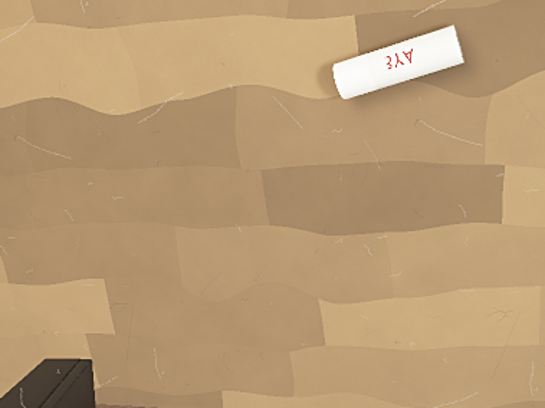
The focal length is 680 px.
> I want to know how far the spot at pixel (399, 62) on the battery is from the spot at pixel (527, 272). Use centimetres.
15.7 cm
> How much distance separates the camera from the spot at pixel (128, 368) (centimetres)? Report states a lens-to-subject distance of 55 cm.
55 cm
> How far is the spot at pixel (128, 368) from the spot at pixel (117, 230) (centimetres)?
12.1 cm
